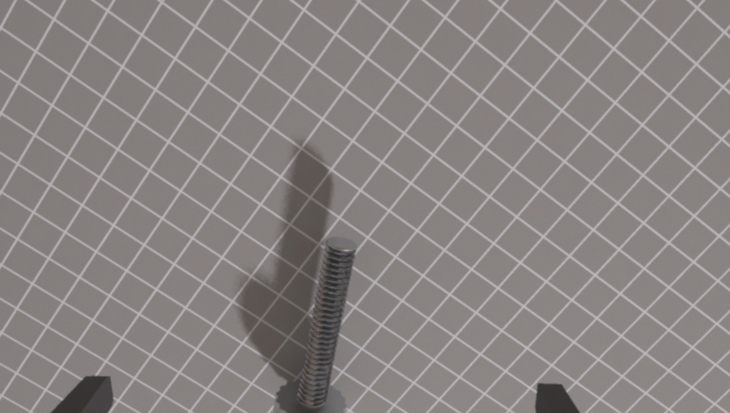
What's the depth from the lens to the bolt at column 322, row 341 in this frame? About 160 mm.
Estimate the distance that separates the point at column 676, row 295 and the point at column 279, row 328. roughly 107 mm
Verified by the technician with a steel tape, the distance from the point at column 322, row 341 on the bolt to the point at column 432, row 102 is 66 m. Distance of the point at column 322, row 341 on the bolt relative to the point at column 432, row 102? Roughly 66 mm. The 66 m figure must have the wrong number or unit.
